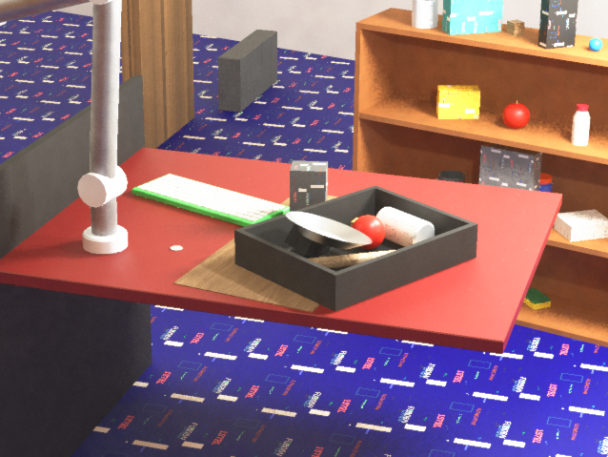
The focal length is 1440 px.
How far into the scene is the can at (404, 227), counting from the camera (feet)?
9.8

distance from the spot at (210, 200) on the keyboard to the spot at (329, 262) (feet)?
1.5

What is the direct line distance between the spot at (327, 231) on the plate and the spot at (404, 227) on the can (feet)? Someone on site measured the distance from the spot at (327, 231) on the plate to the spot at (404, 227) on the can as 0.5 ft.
0.5

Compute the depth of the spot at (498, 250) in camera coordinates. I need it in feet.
9.2

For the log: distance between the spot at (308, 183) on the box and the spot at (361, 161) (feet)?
3.5

